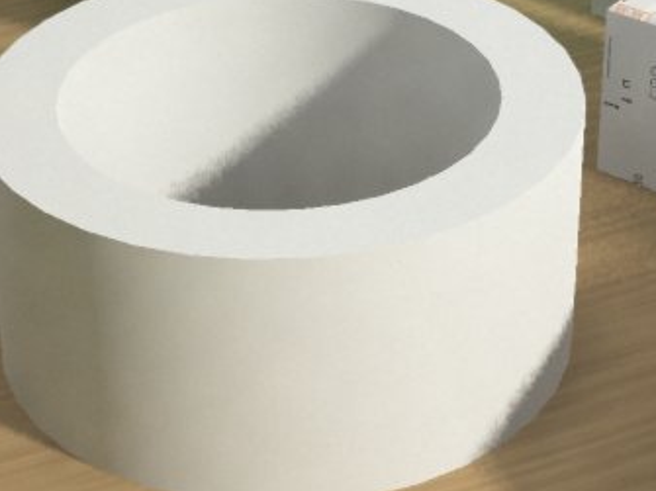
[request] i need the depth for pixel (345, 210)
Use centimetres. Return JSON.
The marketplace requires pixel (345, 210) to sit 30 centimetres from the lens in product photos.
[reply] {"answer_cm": 34.4}
